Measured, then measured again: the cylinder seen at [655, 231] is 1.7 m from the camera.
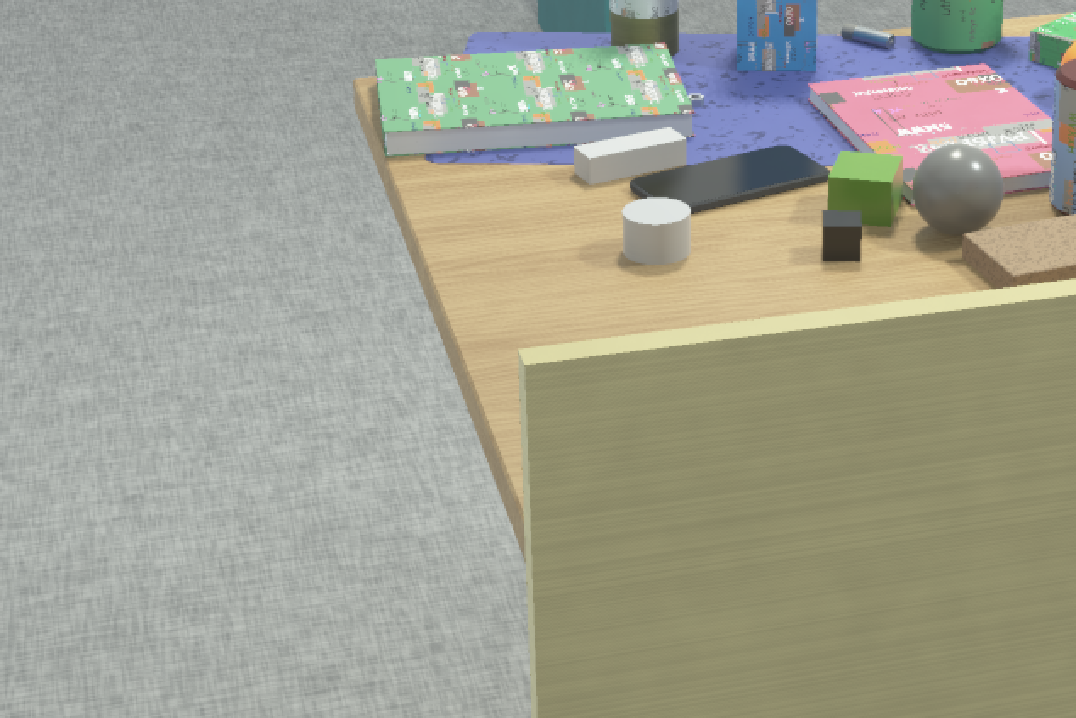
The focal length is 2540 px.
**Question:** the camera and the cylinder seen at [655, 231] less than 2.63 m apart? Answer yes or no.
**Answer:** Yes

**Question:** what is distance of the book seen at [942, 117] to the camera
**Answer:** 1.93 m

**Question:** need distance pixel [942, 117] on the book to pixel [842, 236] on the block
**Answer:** 0.25 m

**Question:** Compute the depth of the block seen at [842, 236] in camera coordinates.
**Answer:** 1.71 m

